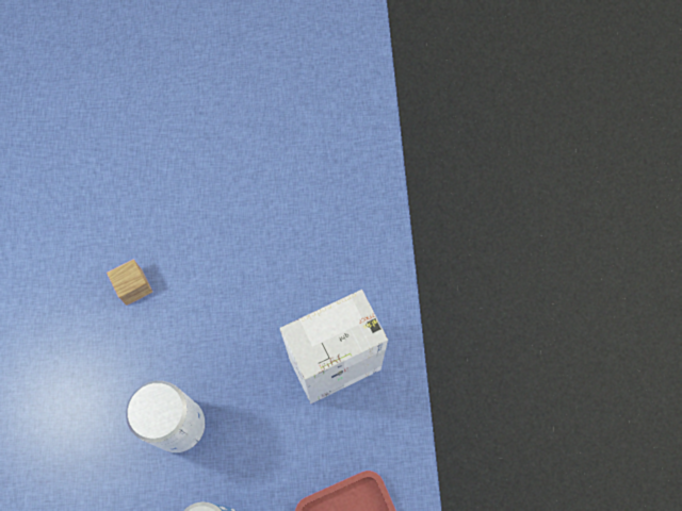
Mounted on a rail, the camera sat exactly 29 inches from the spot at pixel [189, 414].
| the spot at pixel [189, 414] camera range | 29 inches |
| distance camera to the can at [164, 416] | 28 inches |
